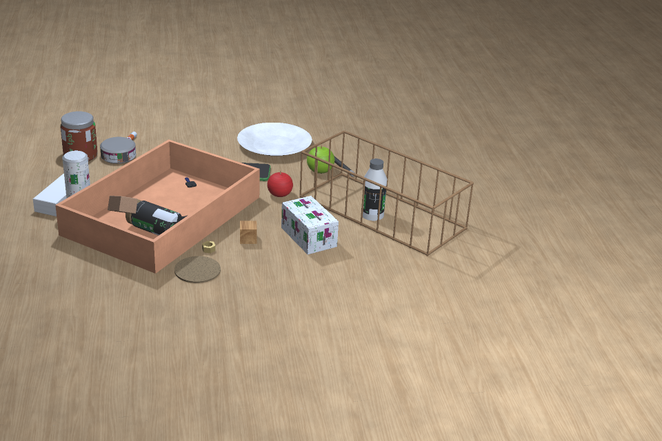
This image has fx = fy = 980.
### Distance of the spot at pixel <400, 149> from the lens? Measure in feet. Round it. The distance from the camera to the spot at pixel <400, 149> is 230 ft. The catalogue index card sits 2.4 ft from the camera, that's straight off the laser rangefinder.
230 ft can't be right. It looks like about 8 ft.

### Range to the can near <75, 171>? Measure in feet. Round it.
Approximately 7 ft.

